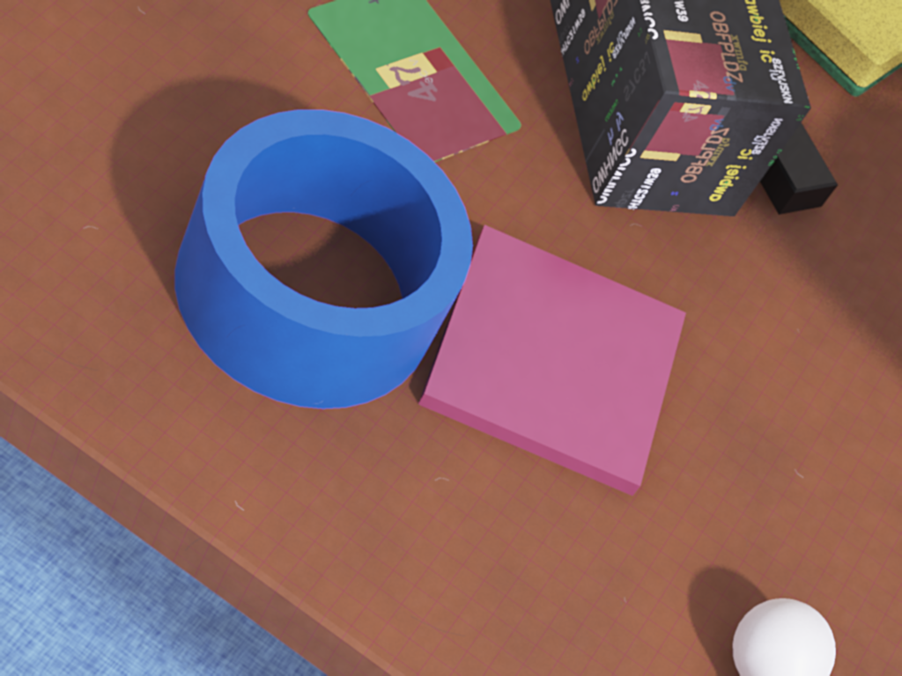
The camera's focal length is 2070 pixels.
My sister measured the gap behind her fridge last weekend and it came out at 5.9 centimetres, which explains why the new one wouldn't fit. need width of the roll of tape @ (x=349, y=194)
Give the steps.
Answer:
Distance ≈ 72.2 cm
Opposite edges: (195, 207), (447, 312)
Span in pixels = √((447 - 195)² + (312 - 207)²) = 273 px
Actual span = distance × span in pixels / focal length = 72.2 × 273 / 2070 = 9.5 cm
